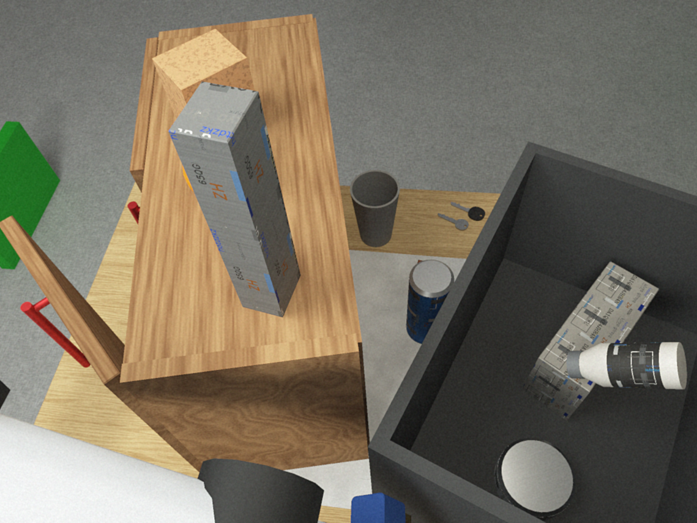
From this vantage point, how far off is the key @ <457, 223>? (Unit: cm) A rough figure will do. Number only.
88
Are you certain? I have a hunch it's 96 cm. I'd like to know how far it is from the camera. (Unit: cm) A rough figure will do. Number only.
88
